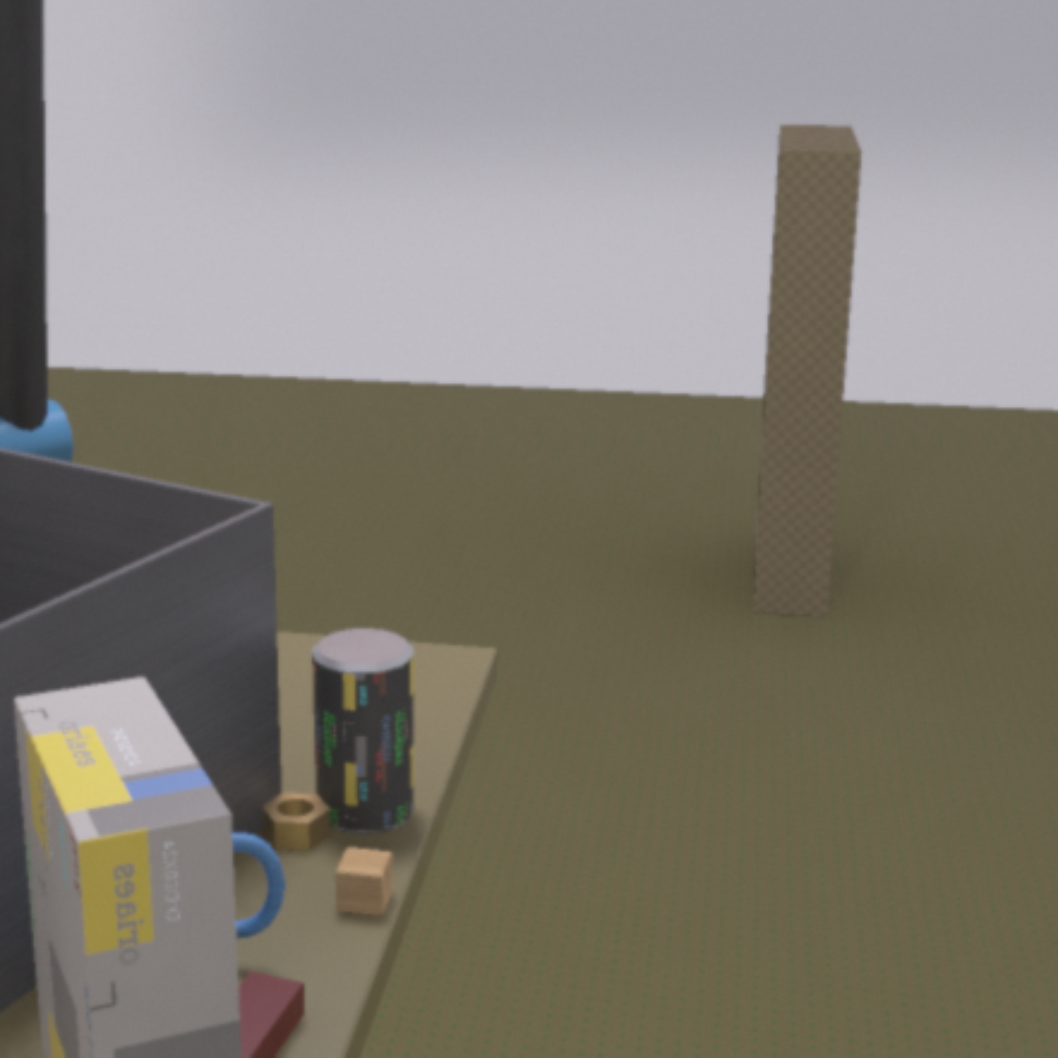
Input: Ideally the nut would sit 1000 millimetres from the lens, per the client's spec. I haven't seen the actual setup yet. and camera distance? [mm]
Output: 1104 mm
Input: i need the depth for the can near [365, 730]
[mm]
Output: 1100 mm
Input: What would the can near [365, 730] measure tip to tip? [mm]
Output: 133 mm
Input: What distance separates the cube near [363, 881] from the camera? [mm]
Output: 1028 mm
